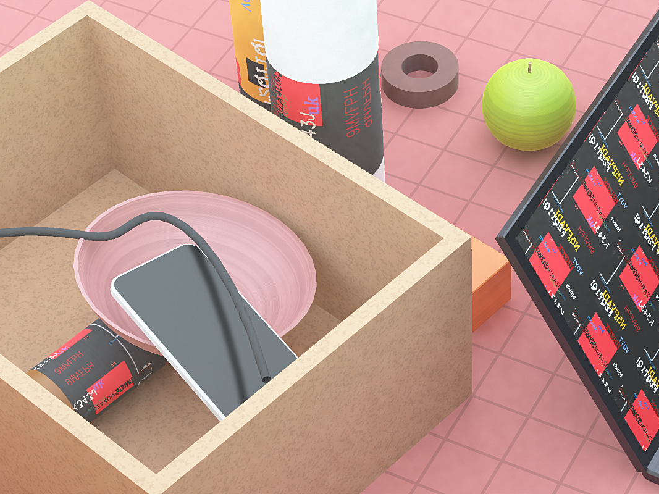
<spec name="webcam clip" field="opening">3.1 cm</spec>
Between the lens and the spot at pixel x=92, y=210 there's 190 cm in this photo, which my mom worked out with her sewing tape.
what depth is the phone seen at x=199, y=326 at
162 cm.

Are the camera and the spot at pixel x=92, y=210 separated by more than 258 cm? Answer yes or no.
No.

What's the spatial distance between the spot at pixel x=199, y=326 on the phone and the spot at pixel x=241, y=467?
16 cm.

